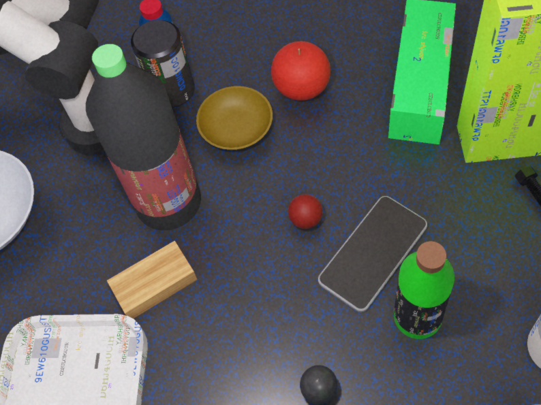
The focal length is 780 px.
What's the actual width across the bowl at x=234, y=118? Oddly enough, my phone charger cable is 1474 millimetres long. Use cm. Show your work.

Depth ~ 108.7 cm
Endpoints: (196, 118), (272, 118)
Size in pixels = 272 - 196 = 76 px
Physical size = depth * size in pixels / focal length = 108.7 * 76 / 780 = 10.6 cm
